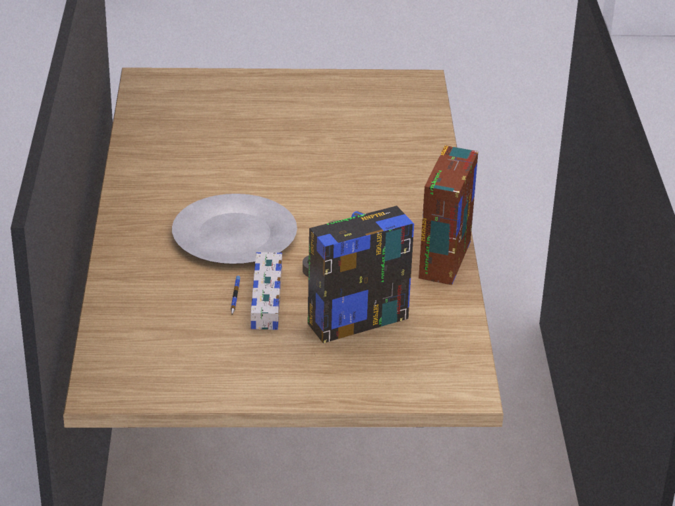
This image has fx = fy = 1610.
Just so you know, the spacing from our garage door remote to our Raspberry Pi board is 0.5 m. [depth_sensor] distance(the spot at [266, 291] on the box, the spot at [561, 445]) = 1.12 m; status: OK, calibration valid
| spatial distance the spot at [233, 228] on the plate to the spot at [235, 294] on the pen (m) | 0.22 |
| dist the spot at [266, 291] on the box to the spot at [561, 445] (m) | 1.12 |
